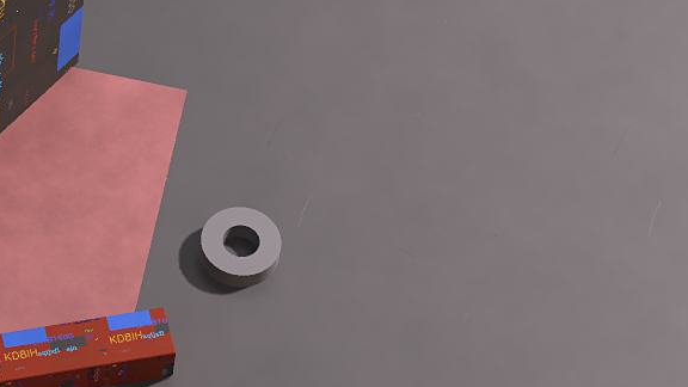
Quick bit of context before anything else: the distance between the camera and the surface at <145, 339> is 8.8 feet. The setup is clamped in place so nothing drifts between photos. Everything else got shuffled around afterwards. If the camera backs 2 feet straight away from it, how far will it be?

That would be 10.8 feet.

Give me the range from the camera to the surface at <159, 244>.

Depth: 9.1 feet.

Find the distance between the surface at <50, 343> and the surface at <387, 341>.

It comes to 0.8 feet.

